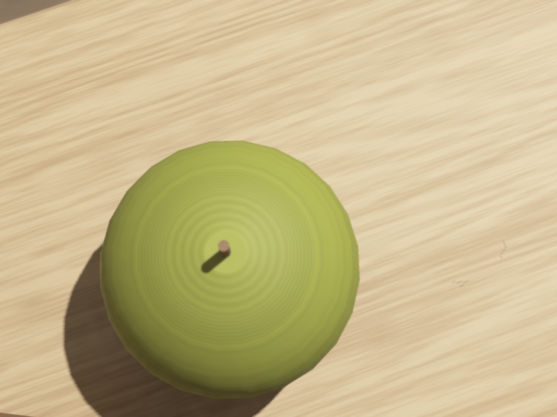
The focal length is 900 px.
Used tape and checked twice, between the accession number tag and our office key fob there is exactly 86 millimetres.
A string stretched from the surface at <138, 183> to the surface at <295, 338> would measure 56 millimetres.
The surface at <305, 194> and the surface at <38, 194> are 96 millimetres apart.
